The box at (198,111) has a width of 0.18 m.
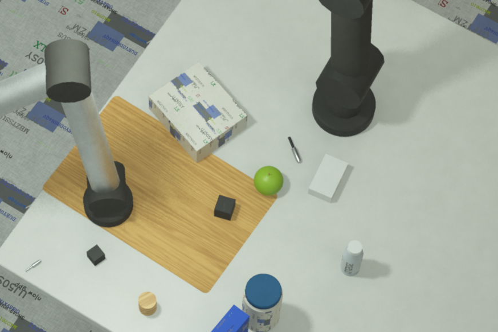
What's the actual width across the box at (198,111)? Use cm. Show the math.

True span ≈ 18.0 cm (from the question)
Answer: 18.0 cm
